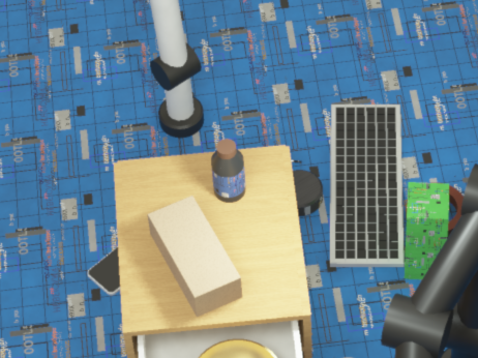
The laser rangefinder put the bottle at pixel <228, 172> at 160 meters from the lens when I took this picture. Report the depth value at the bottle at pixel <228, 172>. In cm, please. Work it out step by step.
160 meters can't be right, so I'll go by the picture.
Real span ≈ 4.8 cm
Opposite edges: (212, 172), (243, 169)
Apparent span = √((243 - 212)² + (172 - 169)²) = 31 px
Focal length ≈ 1840 px
Distance from the camera = focal length · real span / apparent span = 1840 · 4.8 / 31 = 284.9 cm
